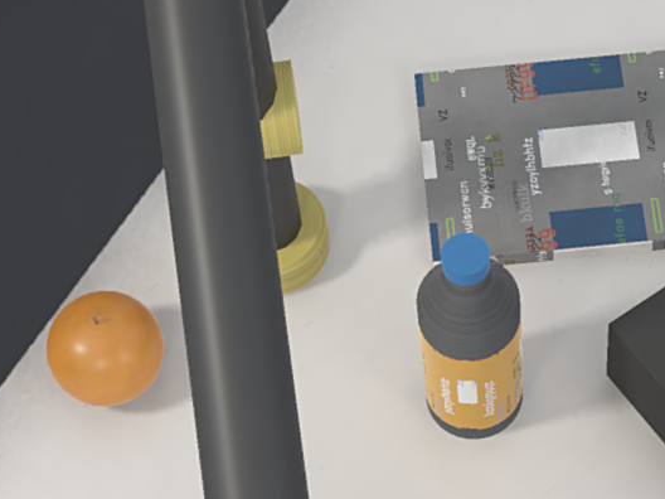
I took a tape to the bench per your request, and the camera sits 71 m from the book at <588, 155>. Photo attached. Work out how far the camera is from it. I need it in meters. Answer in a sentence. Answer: Roughly 1.676 m. The 71 m figure must have the wrong number or unit.
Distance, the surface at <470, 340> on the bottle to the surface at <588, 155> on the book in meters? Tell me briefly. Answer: About 0.262 m.
